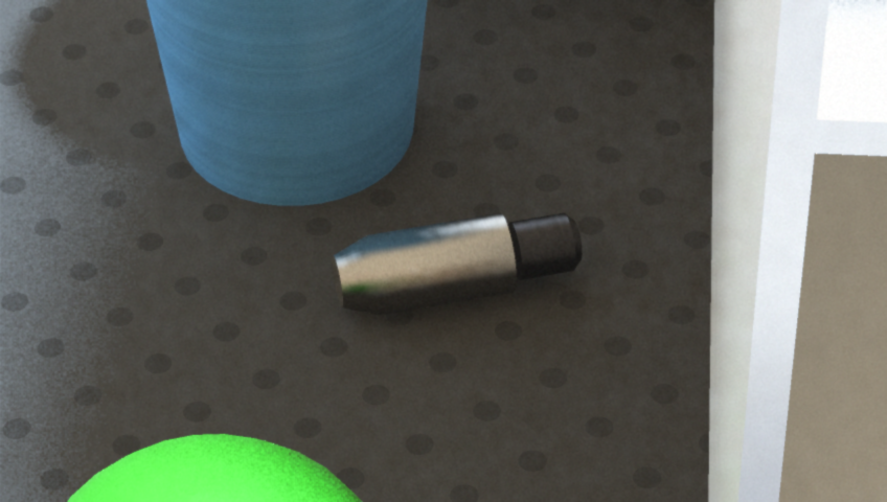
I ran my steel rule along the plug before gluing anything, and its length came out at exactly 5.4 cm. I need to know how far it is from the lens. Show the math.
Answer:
Physical size = 5.4 cm (given)
Edges: (334, 282), (581, 239)
Apparent size = sqrt((581 - 334)^2 + (282 - 239)^2) = 251 px
Focal length ≈ 2910 px
Depth = focal length * physical size / apparent size = 2910 * 5.4 / 251 = 62.6 cm
